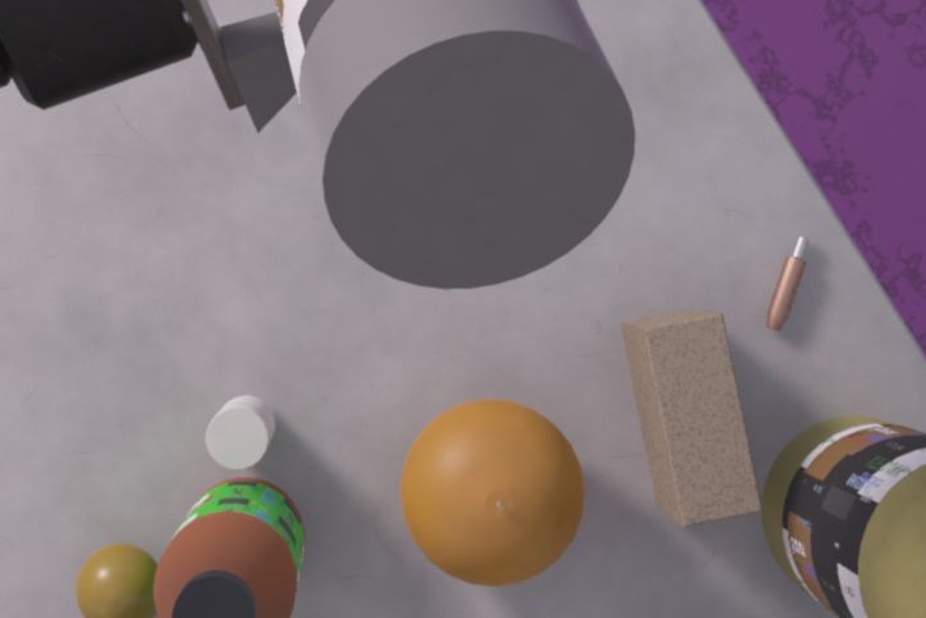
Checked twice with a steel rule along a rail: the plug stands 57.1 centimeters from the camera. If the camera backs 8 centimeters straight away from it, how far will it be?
That would be 65.1 centimeters.
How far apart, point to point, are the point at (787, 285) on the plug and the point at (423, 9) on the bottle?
32 centimeters
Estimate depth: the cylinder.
53.1 centimeters.
